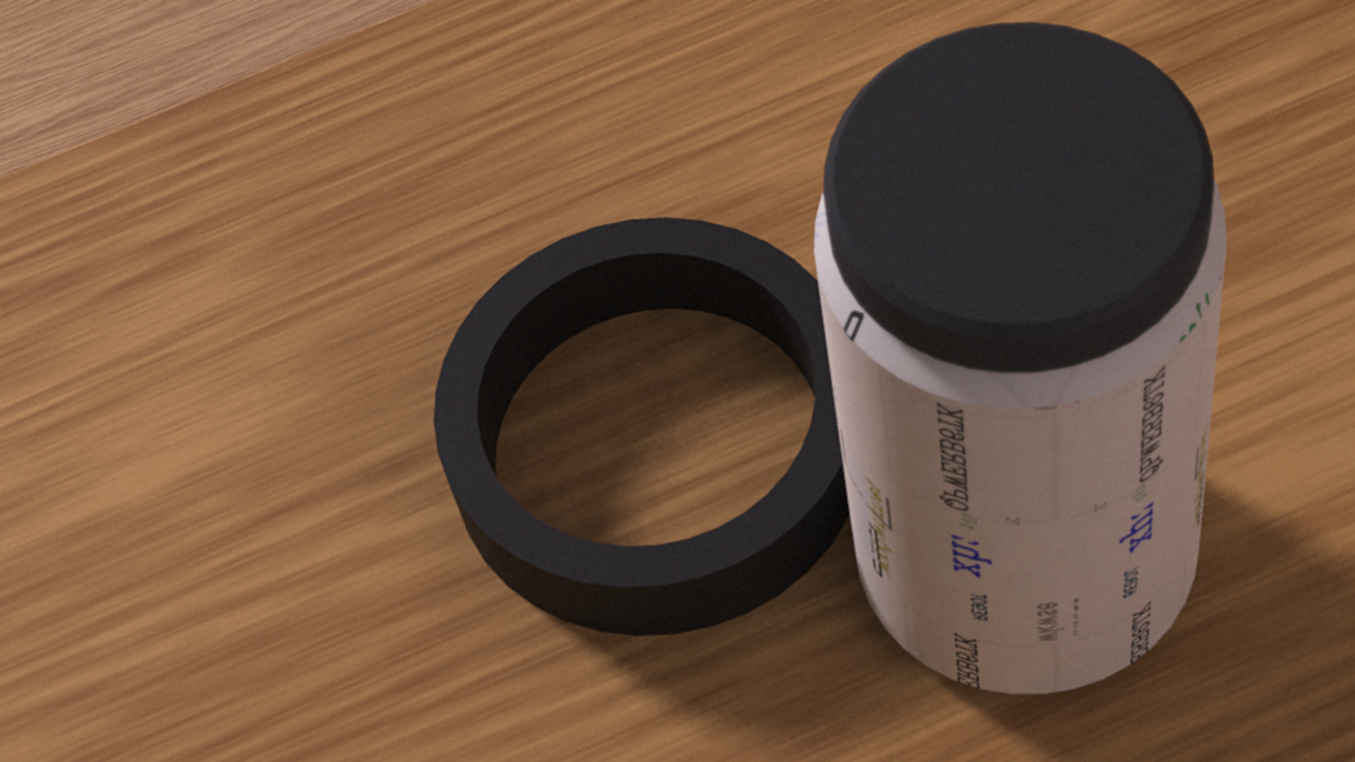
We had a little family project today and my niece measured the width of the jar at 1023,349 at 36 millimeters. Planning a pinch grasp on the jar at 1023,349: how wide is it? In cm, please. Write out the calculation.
Real span = 3.6 cm, as given
So the width is 3.6 cm.
